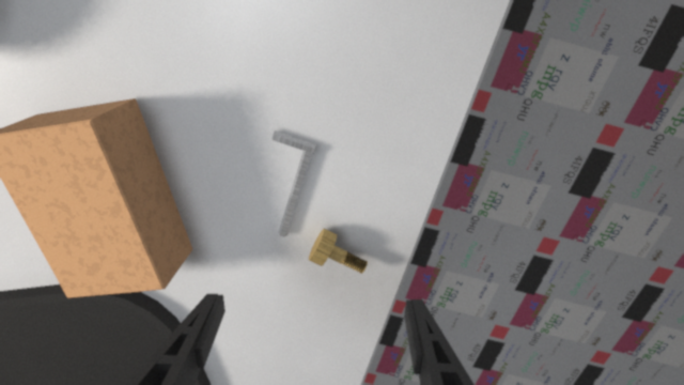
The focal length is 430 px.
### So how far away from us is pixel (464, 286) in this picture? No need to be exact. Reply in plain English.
It's 43 inches away.

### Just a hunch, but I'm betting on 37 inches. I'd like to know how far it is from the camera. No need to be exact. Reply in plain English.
I'd say 43 inches.

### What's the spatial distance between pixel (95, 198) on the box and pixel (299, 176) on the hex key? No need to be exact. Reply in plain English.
Straight line: 4 inches.

